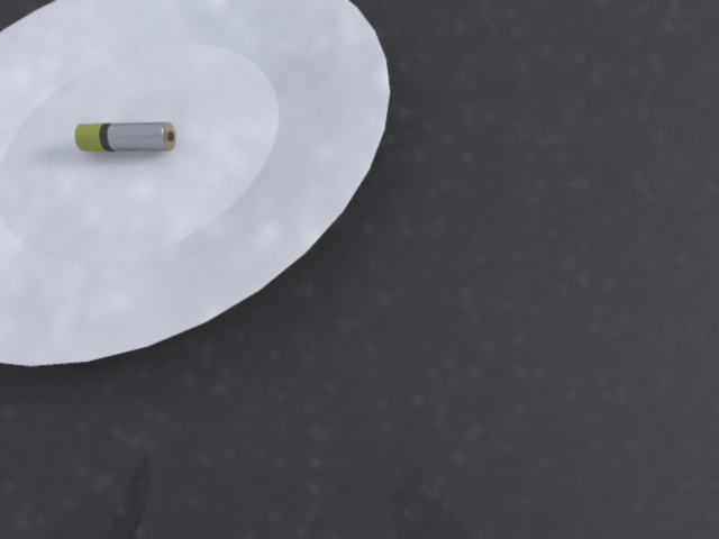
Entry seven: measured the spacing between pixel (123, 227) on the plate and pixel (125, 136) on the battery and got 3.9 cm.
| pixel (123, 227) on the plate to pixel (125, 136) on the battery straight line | 3.9 cm |
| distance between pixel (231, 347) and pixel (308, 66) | 12.4 cm |
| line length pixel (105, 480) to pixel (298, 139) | 15 cm |
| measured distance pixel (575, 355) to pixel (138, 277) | 14 cm |
